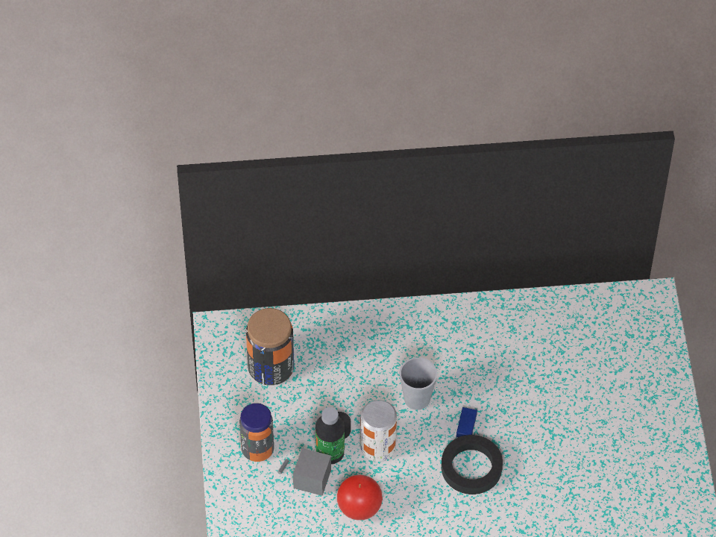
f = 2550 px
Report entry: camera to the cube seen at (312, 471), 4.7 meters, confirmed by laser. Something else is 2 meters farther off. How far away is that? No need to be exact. 6.7 meters
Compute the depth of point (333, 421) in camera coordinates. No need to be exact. 4.7 meters
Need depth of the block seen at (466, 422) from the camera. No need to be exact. 4.8 meters
